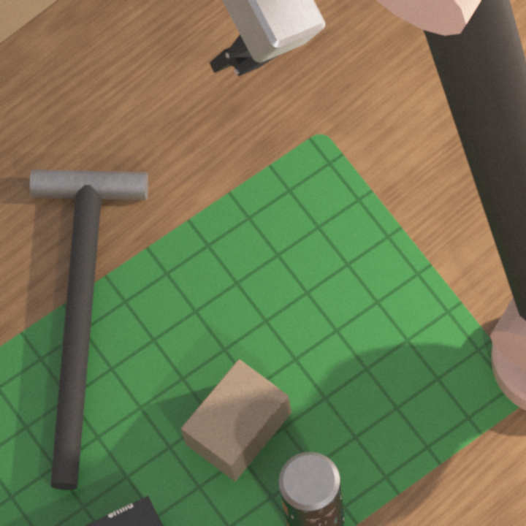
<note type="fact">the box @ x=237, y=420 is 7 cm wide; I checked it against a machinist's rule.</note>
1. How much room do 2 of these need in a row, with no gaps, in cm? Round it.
14 cm
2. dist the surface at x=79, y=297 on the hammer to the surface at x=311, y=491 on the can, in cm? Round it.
26 cm
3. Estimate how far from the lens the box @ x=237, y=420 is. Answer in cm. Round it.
172 cm
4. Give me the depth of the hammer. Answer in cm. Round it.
178 cm
